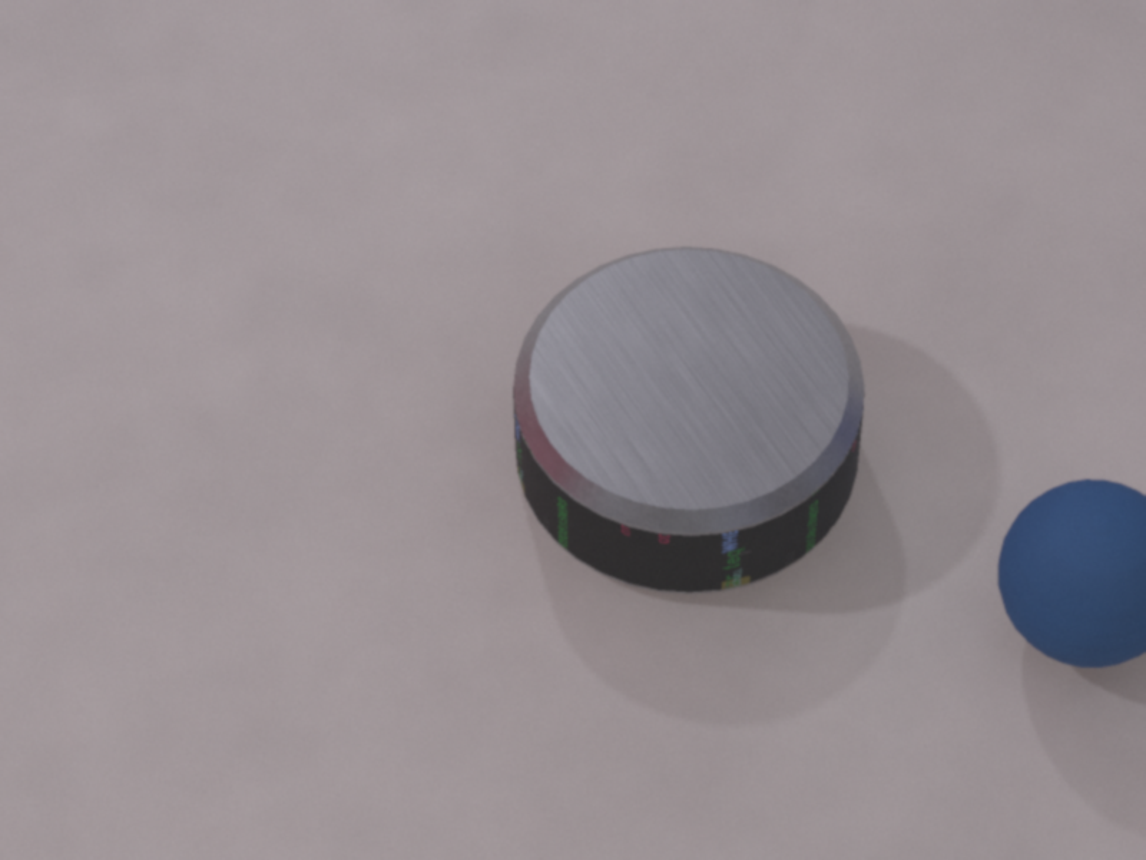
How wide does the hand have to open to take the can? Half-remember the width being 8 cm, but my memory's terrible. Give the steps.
Depth ≈ 90.6 cm
Endpoints: (513, 407), (860, 432)
Size in the image = sqrt((860 - 513)^2 + (432 - 407)^2) = 348 px
Focal length ≈ 3770 px
Physical size = depth * size in the image / focal length = 90.6 * 348 / 3770 = 8.4 cm
